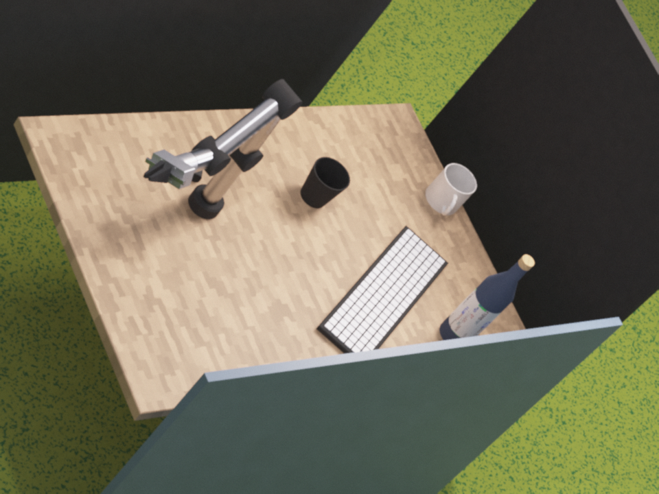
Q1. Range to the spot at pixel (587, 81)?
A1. Maybe 4.53 m.

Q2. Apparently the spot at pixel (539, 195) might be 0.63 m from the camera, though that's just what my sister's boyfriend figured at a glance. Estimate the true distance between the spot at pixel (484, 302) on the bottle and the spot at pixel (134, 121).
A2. Roughly 0.85 m.

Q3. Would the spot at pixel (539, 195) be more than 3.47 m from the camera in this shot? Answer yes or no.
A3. Yes.

